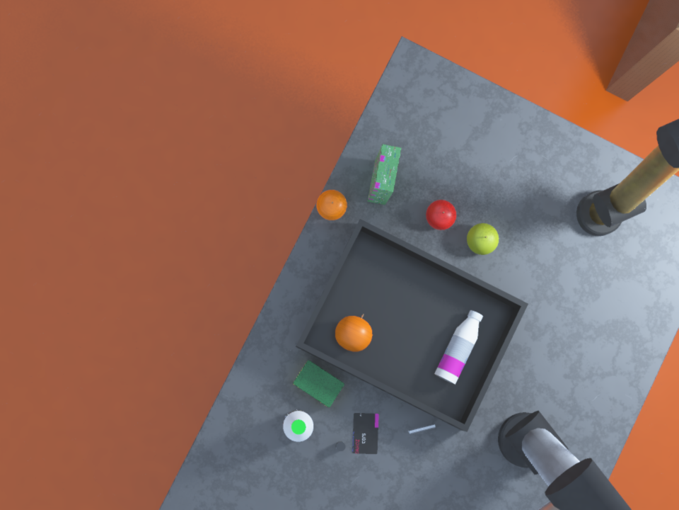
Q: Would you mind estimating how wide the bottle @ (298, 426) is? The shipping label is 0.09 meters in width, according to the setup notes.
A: approx. 0.06 meters
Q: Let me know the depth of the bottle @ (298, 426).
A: approx. 2.35 meters
